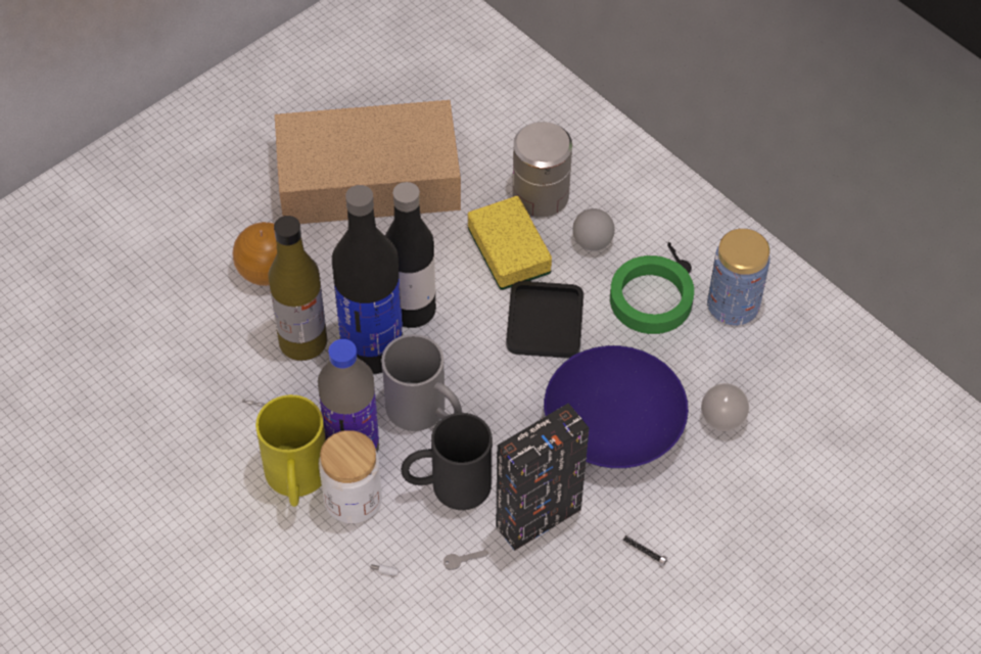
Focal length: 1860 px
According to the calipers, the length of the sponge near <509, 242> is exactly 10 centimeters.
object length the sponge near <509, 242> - 10 centimeters
